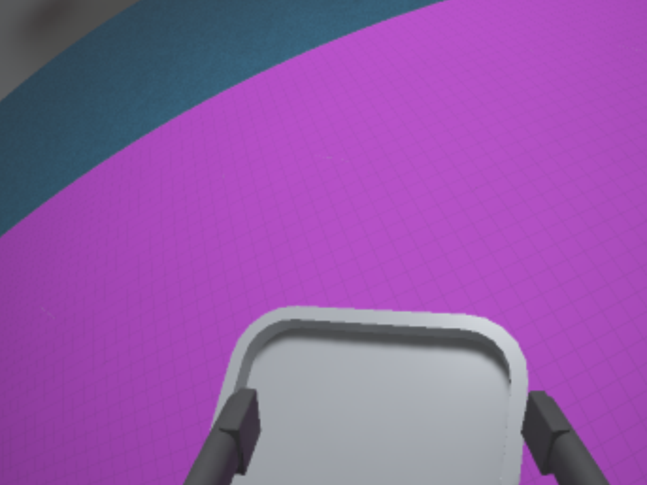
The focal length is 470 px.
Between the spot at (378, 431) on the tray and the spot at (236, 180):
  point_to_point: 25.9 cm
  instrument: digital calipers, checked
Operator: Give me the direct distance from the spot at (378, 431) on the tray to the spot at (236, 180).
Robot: 25.9 cm
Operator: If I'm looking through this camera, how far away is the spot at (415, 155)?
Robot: around 35.6 cm
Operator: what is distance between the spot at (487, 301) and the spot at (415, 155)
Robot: around 14 cm
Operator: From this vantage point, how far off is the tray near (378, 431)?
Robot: around 23.9 cm
